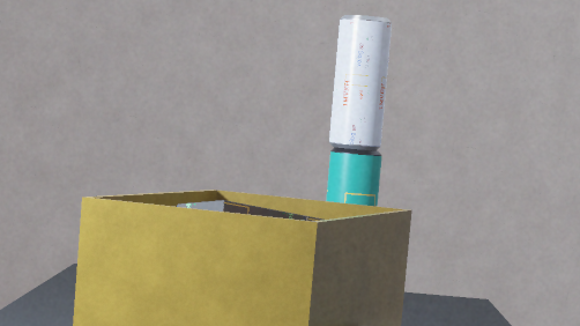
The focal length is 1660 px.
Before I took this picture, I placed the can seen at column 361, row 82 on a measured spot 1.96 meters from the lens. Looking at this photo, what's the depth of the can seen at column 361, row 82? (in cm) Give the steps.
Depth ≈ 196.0 cm (your figure)
So the depth is 196.0 cm.
